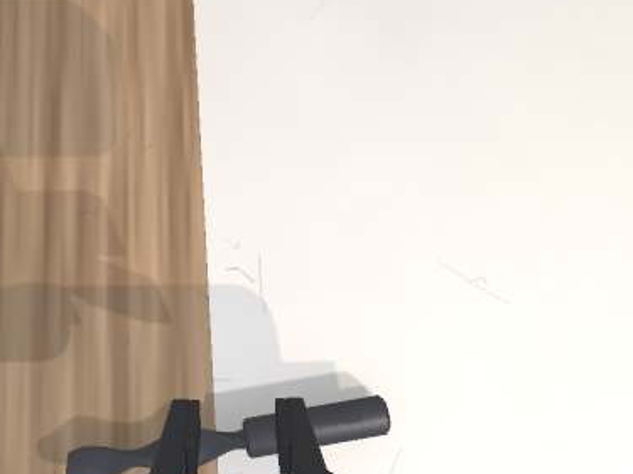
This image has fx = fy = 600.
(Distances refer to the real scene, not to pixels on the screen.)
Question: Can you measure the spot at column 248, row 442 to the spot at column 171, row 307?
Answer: approx. 0.046 meters

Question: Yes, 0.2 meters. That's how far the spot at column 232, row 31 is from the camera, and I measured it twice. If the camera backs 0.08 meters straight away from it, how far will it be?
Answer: 0.28 meters

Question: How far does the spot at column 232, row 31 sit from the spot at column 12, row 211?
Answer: approx. 0.091 meters

